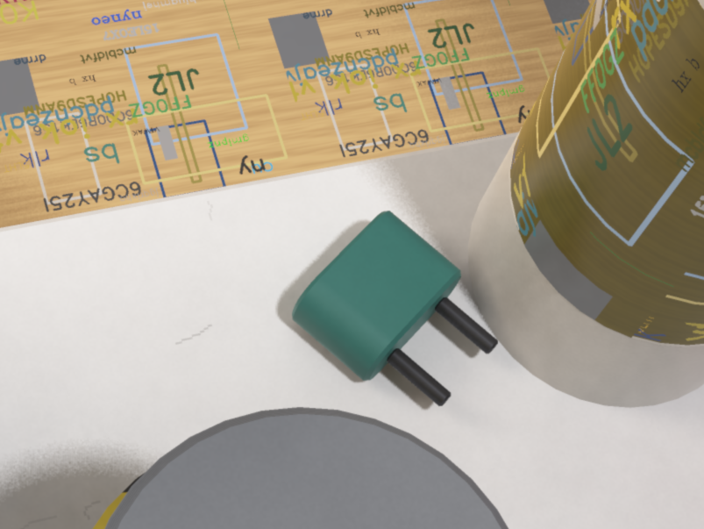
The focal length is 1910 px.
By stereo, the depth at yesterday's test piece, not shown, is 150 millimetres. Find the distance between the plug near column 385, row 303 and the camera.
455 millimetres.

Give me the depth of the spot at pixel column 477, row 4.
1319 millimetres.

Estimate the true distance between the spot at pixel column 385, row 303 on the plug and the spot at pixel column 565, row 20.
901 millimetres.

